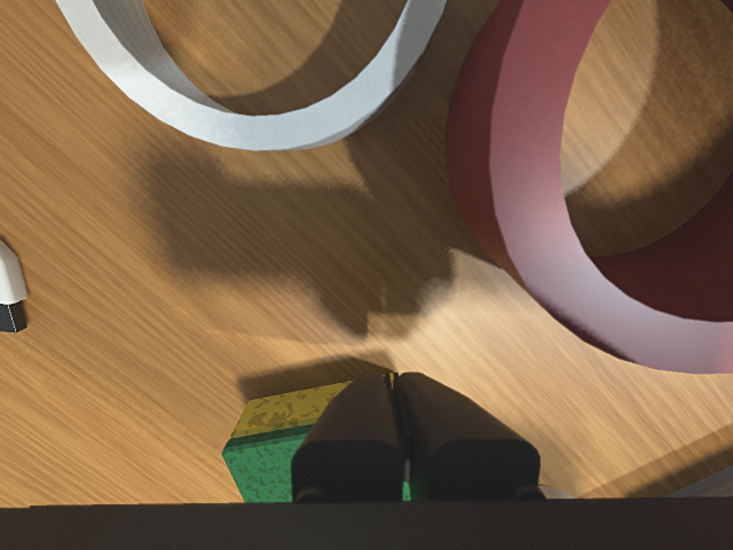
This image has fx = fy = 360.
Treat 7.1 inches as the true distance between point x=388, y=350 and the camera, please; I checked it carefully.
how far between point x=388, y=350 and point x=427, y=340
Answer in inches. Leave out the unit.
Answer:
0.8
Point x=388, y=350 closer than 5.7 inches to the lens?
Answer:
No
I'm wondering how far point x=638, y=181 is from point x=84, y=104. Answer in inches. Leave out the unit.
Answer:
9.2
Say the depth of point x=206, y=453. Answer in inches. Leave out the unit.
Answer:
8.2
